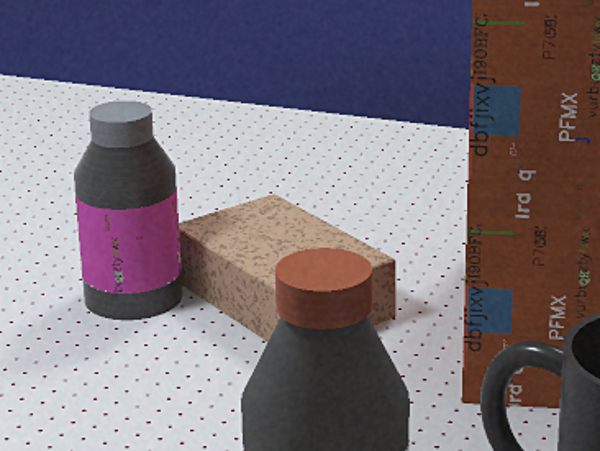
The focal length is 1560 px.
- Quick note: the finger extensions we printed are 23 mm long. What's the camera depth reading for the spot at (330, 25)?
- 3291 mm
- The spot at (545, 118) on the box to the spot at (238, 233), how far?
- 207 mm
